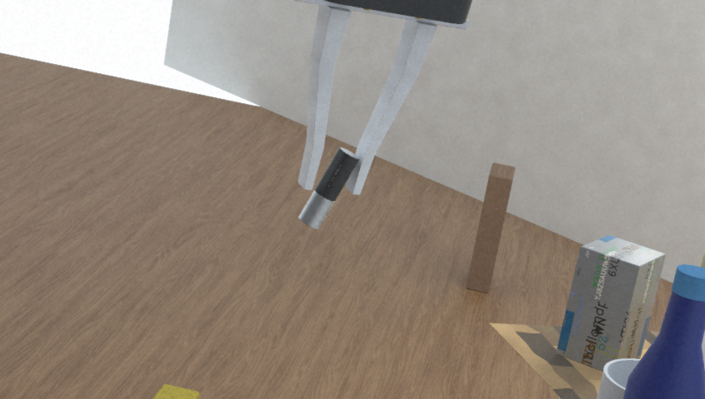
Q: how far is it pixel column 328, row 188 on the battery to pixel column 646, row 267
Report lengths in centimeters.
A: Roughly 67 cm.
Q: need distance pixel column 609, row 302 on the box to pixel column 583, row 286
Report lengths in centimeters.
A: Roughly 3 cm.
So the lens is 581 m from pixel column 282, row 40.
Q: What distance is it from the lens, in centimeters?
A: That 581 m doesn't fit this picture. I'd estimate 581 cm.
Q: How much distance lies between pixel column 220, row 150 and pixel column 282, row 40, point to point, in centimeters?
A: Roughly 84 cm.
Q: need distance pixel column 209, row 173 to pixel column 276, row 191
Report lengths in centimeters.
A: Roughly 25 cm.
